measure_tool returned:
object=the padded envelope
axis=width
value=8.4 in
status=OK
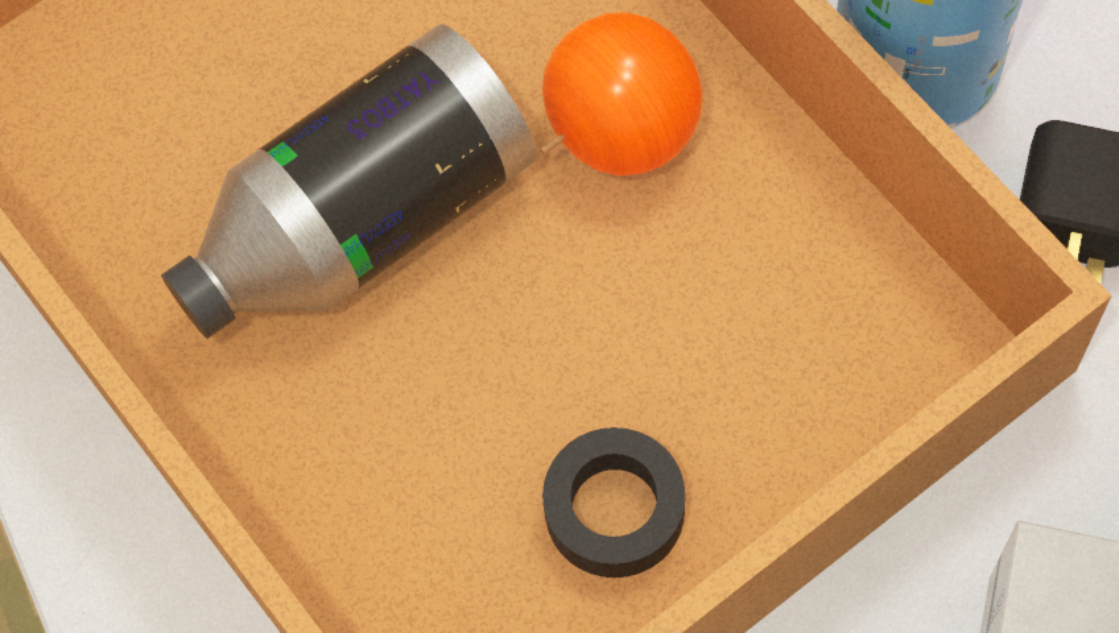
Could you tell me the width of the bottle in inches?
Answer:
2.5
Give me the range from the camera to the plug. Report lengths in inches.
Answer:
34.1
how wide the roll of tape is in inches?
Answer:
2
